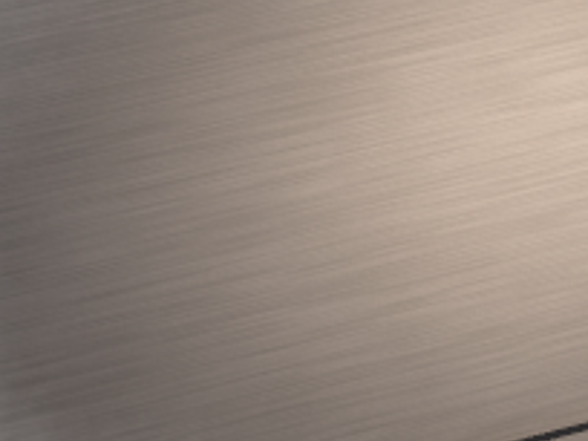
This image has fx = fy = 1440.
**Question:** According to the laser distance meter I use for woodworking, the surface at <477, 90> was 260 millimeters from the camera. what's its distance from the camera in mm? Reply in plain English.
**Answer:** The distance between the lens and the surface at <477, 90> is 260 millimeters.

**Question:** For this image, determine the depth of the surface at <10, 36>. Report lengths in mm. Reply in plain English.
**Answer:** The surface at <10, 36> is at a depth of 237 millimeters.

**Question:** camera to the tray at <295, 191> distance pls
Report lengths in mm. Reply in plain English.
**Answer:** The range from the camera to the tray at <295, 191> is 249 millimeters.

